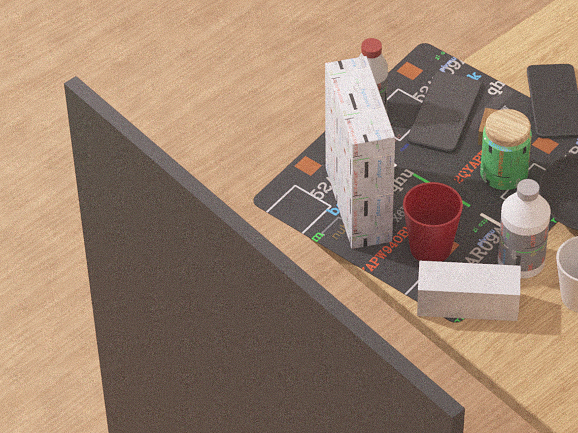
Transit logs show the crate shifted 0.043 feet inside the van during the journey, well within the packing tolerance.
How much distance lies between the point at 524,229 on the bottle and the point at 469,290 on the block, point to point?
The point at 524,229 on the bottle and the point at 469,290 on the block are 0.4 feet apart.

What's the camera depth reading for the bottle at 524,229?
The depth of the bottle at 524,229 is 10.3 feet.

